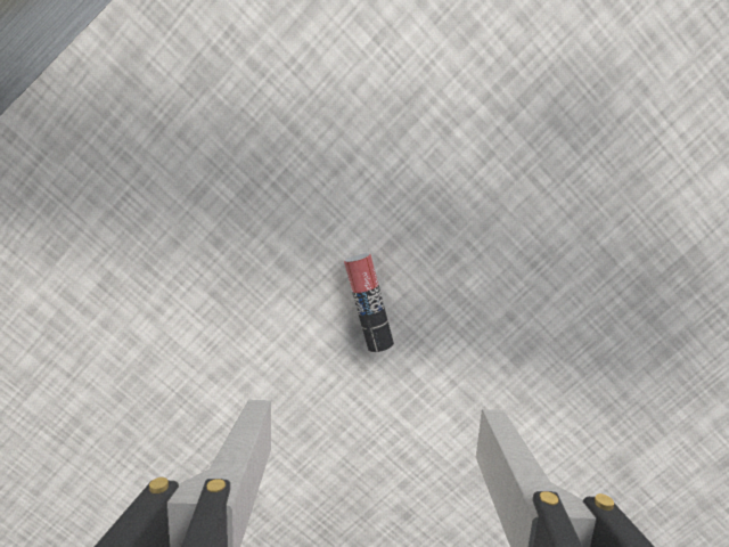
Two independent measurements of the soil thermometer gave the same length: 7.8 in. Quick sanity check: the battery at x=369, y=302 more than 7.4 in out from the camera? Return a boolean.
true

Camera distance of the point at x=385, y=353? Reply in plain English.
Maybe 10 in.

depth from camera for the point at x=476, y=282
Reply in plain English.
Estimated at 9.6 in.

